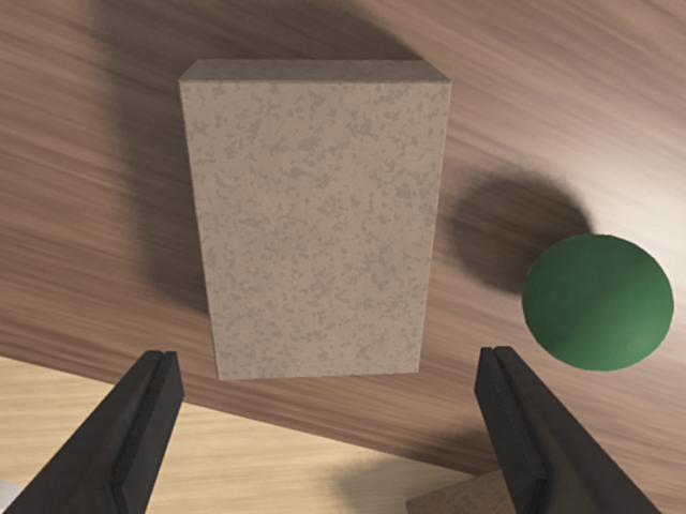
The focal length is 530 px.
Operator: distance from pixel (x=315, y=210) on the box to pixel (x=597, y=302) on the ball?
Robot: 127 mm or so.
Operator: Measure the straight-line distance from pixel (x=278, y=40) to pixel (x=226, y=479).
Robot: 278 mm
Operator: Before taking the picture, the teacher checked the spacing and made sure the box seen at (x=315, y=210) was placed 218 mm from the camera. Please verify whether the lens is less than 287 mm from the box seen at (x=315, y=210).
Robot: Yes
